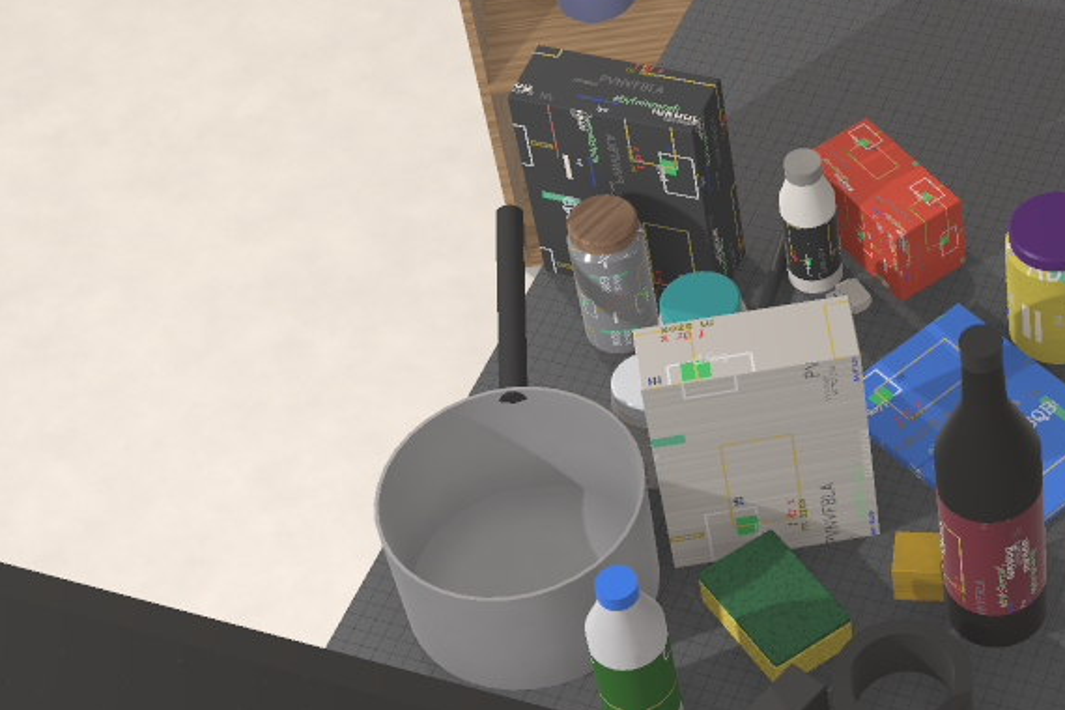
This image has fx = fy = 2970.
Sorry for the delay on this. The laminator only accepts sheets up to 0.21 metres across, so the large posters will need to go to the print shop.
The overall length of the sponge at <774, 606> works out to 0.11 metres.
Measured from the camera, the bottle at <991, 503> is 2.07 metres away.
